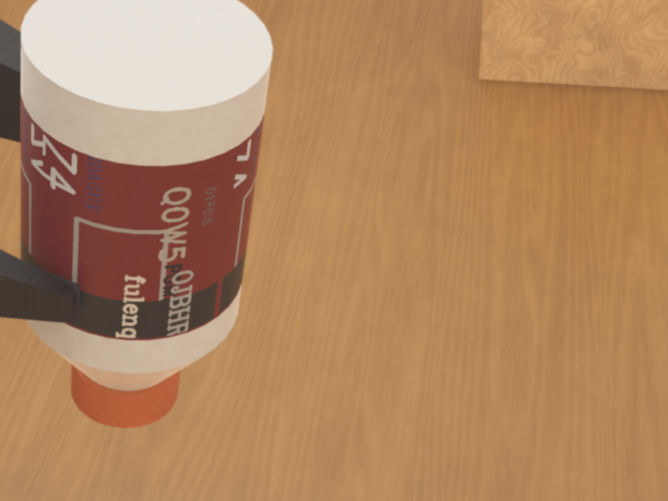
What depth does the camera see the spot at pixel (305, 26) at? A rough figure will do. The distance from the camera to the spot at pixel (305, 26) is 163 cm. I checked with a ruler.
According to the information above, 163 cm.
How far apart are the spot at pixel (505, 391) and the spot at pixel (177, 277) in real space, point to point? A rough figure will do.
91 cm
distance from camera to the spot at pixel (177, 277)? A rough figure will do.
That's 28 cm.
